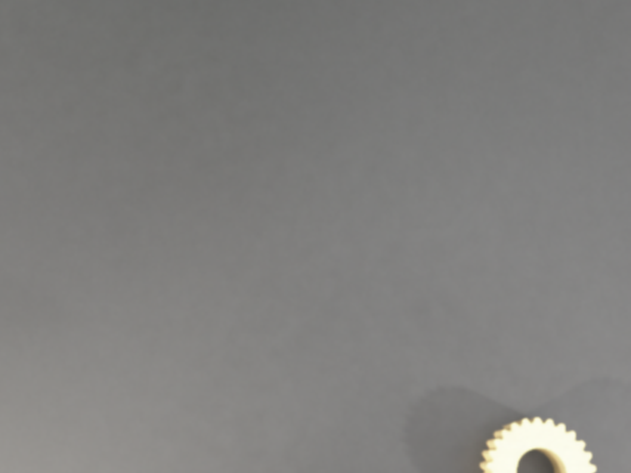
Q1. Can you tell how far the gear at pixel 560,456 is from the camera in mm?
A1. 150 mm

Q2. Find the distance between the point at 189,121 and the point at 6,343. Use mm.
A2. 91 mm

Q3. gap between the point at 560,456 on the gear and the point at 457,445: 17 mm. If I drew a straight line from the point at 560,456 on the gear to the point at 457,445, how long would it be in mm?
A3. 17 mm

